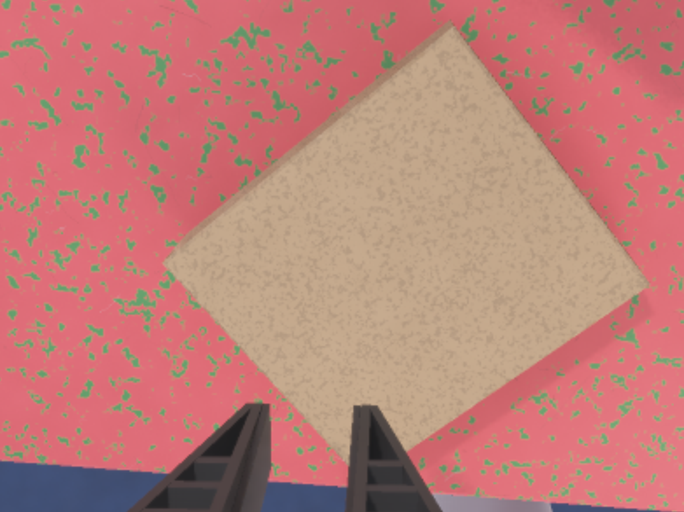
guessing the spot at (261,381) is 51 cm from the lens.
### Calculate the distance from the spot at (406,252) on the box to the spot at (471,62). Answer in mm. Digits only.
45

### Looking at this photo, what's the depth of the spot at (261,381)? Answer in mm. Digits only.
246

